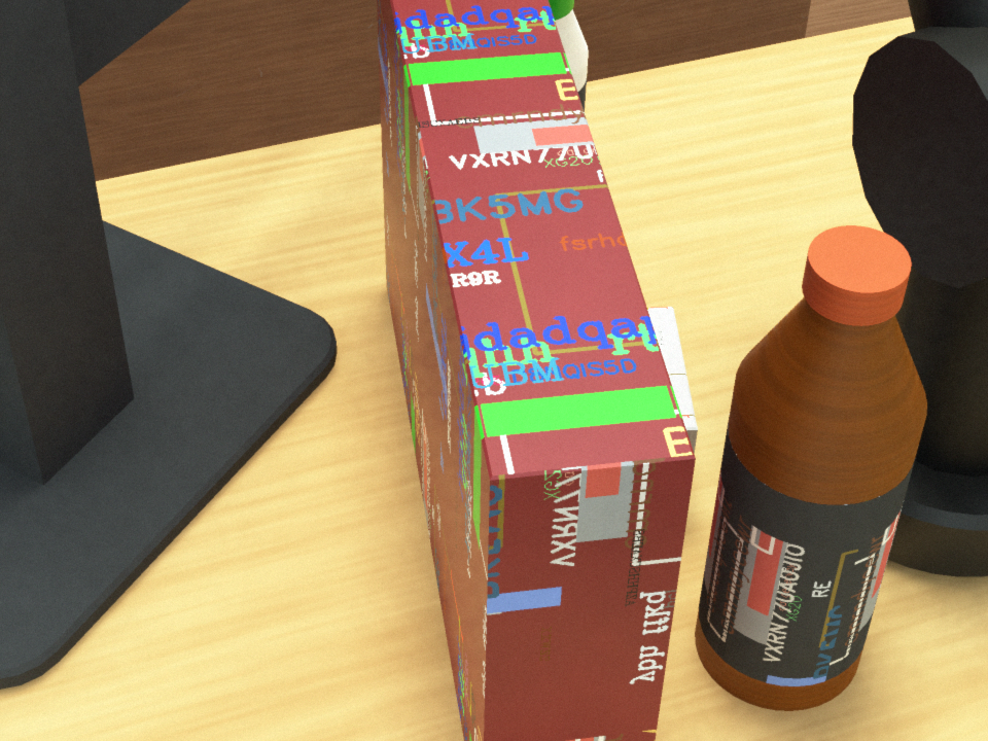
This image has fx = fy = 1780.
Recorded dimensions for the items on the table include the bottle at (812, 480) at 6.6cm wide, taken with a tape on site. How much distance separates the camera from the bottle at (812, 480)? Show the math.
Actual size ≈ 6.6 cm, as given
Opposite edges: (724, 452), (907, 483)
Size in the image = √((907 − 724)² + (483 − 452)²) = 186 px
Distance from the camera = focal length × actual size ÷ size in the image = 1780 × 6.6 ÷ 186 = 63.2 cm
